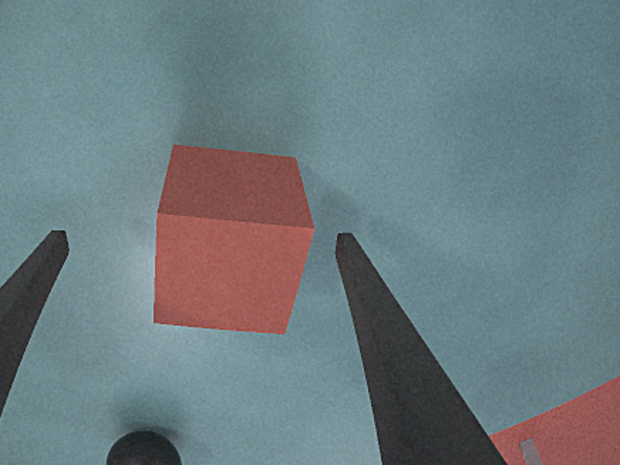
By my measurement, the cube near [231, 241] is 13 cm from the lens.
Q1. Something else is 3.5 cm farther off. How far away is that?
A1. It works out to 16.5 cm.

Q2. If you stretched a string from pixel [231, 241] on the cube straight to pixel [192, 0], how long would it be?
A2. I get 7.4 cm.

